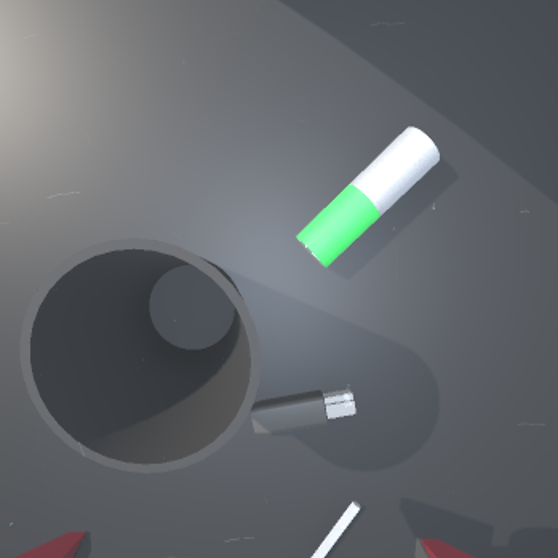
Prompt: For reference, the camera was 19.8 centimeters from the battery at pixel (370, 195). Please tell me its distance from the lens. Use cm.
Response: It's 19.8 centimeters.

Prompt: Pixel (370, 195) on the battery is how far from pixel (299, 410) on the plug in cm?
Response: I get 10.5 centimeters.

